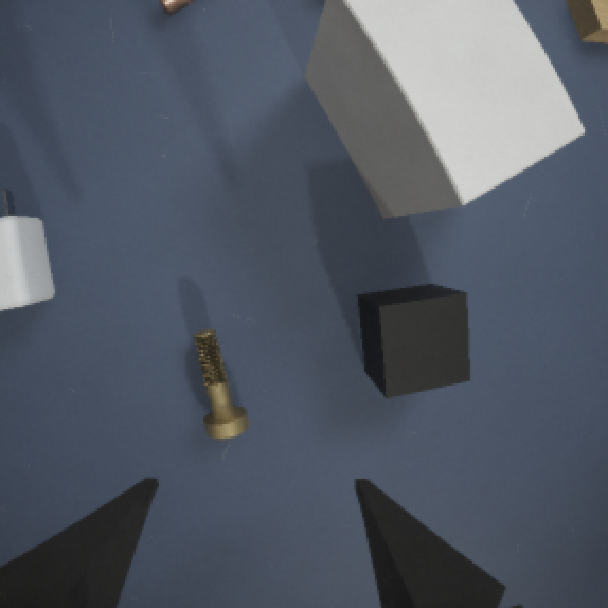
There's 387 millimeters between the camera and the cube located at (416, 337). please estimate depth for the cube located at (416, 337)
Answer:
387 millimeters.
